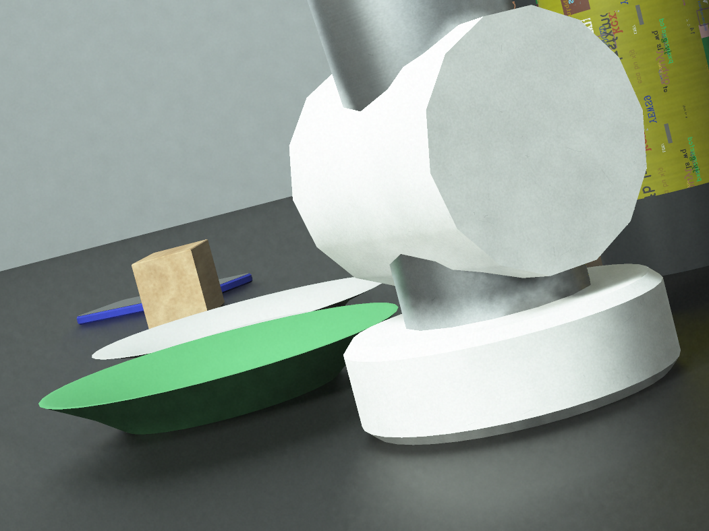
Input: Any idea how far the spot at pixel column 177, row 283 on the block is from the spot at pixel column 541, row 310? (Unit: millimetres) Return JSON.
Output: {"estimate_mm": 667}
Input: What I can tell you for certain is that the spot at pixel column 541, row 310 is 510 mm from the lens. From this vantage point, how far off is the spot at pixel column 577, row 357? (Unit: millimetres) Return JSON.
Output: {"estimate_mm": 497}
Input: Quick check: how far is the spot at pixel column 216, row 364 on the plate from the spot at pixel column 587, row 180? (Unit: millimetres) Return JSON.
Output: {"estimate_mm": 320}
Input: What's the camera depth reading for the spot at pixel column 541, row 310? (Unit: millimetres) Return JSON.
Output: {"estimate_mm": 510}
